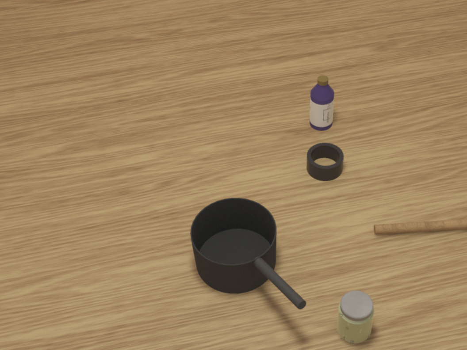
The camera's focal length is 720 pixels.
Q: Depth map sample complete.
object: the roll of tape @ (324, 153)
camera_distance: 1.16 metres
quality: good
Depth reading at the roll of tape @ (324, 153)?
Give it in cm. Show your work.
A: Distance from the camera: about 116.0 cm (as stated)
So the depth is 116.0 cm.
